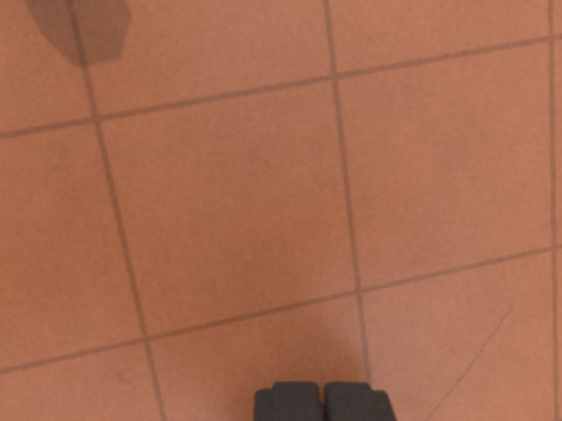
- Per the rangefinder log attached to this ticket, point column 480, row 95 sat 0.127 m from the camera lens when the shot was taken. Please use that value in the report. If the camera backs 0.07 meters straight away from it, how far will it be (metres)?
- 0.197 meters
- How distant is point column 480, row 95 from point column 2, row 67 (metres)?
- 0.085 meters
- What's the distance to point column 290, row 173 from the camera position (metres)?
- 0.123 meters
